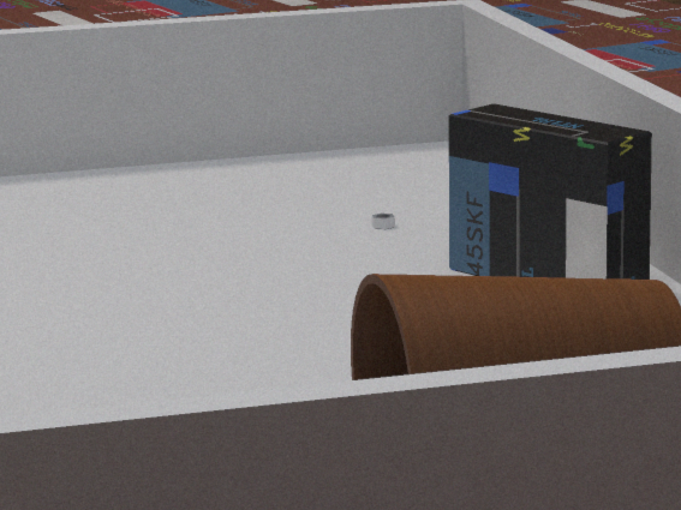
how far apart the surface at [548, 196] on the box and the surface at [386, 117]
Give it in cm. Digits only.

28.5

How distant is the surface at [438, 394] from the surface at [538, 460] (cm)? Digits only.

3.7

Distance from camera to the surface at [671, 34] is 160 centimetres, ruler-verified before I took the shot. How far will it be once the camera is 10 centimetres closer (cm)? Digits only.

150

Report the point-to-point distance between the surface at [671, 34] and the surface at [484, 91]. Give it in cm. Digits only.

37.5

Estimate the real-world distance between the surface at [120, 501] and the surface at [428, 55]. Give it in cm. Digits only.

65

